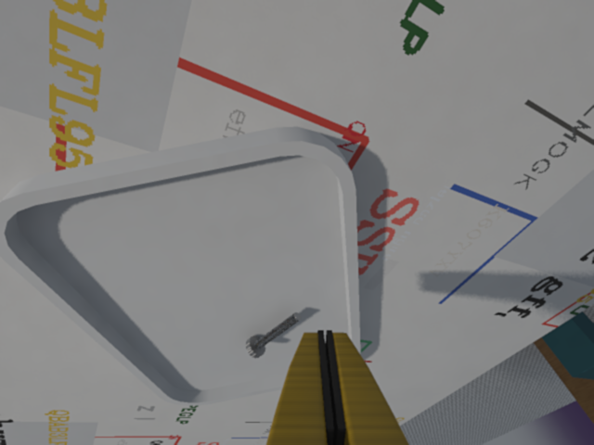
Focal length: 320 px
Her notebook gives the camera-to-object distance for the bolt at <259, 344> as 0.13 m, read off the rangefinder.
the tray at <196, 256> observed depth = 0.1 m.
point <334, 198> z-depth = 0.09 m.
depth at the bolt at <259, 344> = 0.13 m.
